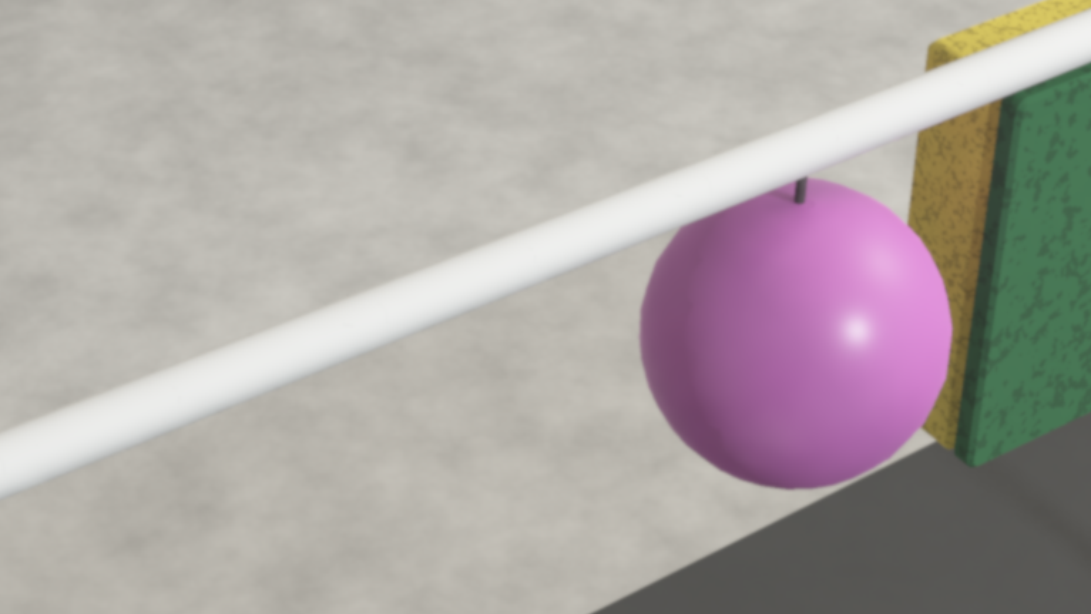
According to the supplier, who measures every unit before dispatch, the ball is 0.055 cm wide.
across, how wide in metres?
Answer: About 0.055 metres, going by the photo. Is 0.055 cm a typo?
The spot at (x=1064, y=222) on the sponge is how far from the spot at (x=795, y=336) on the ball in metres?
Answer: 0.091 metres.
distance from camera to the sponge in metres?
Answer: 0.524 metres.
